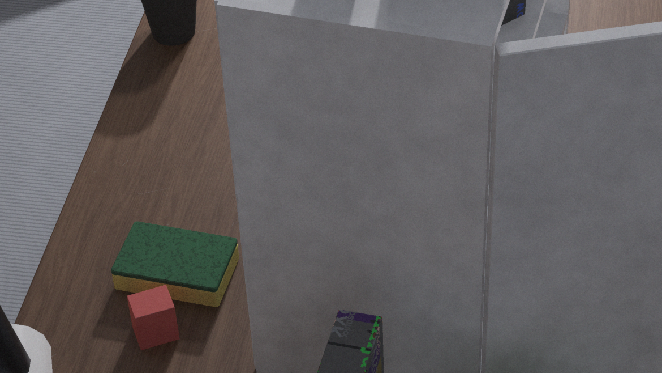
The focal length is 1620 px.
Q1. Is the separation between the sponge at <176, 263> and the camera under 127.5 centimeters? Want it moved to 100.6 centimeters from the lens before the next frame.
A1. No

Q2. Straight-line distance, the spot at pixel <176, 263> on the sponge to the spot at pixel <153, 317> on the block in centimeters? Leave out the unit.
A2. 8

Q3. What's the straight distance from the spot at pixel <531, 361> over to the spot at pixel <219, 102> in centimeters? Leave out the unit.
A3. 53.3

